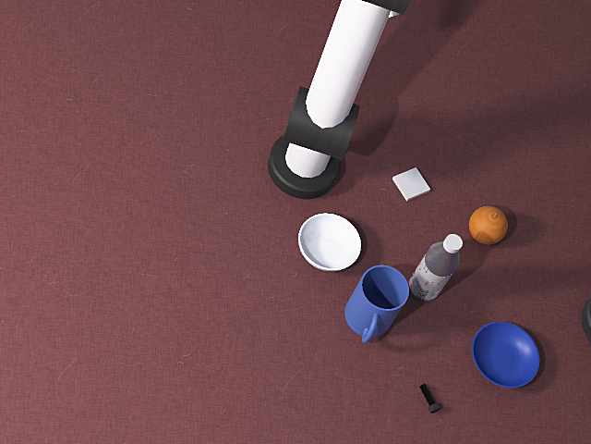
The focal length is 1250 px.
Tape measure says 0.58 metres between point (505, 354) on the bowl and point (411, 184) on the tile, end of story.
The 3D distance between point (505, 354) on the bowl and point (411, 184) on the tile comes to 0.58 metres.
